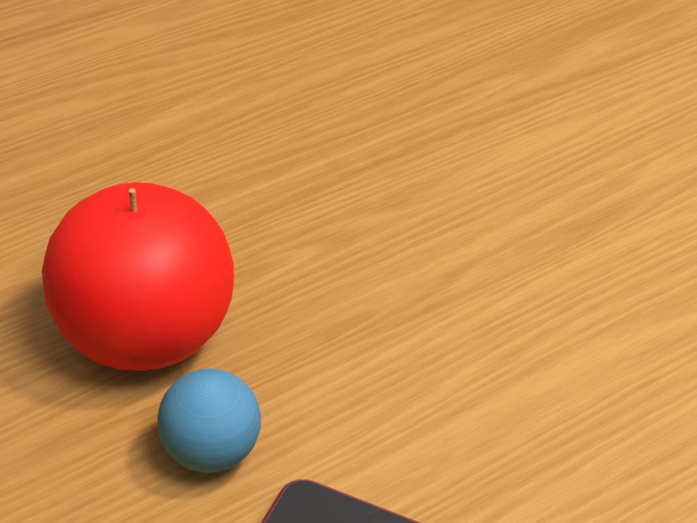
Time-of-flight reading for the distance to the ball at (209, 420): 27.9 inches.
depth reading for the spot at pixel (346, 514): 28.1 inches
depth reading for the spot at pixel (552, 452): 30.1 inches
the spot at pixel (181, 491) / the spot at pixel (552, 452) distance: 7.7 inches
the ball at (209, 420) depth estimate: 27.9 inches
